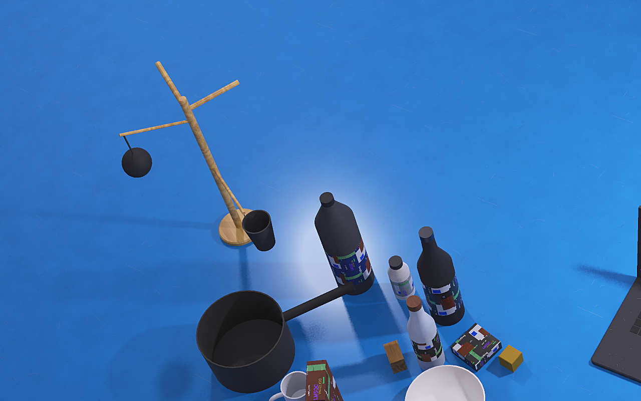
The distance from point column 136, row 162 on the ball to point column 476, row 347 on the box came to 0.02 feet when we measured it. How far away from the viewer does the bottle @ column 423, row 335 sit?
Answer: About 9.3 feet.
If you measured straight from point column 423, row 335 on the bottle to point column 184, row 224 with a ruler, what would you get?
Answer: About 2.6 feet.
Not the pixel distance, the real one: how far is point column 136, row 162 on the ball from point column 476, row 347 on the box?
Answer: Roughly 2.7 feet. The 0.02 feet figure must have the wrong number or unit.
